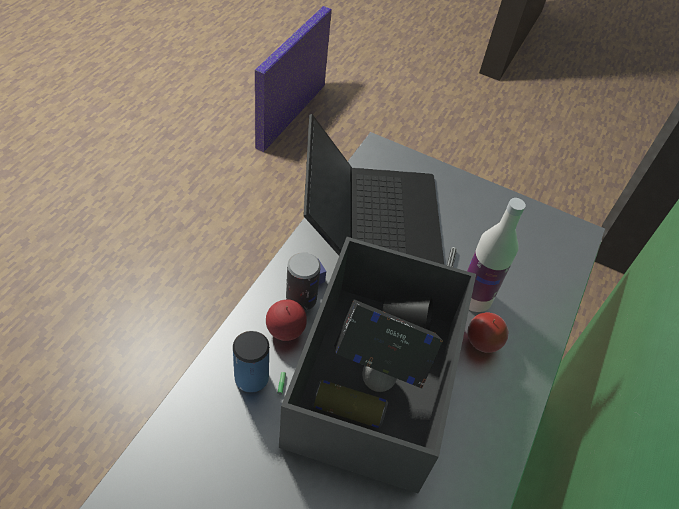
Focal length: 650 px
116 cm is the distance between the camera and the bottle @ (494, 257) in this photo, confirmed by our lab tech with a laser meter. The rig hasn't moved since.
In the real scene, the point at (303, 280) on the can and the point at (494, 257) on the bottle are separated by 34 cm, point to point.
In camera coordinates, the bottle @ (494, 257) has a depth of 116 cm.
